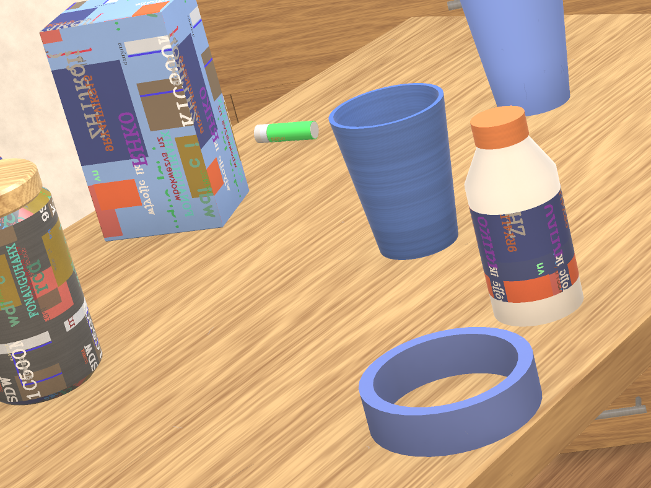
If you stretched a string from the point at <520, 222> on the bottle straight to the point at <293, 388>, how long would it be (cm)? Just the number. 15.5
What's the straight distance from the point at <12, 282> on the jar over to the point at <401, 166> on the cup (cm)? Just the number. 24.3
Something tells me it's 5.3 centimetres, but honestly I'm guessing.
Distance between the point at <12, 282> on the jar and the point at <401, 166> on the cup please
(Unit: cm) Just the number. 24.3
